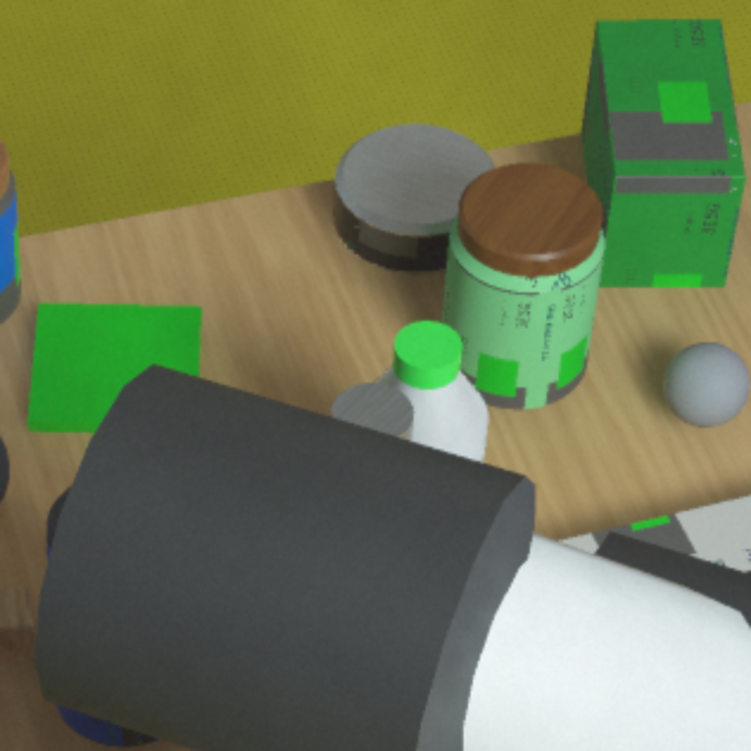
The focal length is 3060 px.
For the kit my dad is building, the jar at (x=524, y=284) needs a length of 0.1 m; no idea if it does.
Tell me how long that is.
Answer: About 0.12 m
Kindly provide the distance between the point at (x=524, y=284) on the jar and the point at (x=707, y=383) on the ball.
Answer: About 0.11 m
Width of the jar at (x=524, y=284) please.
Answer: About 0.07 m
